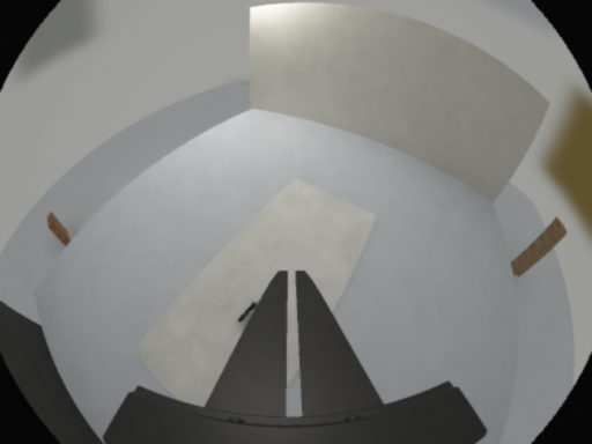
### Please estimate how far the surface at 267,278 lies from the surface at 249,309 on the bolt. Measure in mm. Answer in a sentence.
Taking depth into account, the surface at 249,309 on the bolt and the surface at 267,278 are 63 mm apart.

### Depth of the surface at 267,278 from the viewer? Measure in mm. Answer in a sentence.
The z-distance from the camera to the surface at 267,278 is 314 mm.

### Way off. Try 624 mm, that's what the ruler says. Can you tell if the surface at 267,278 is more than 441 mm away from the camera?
Yes

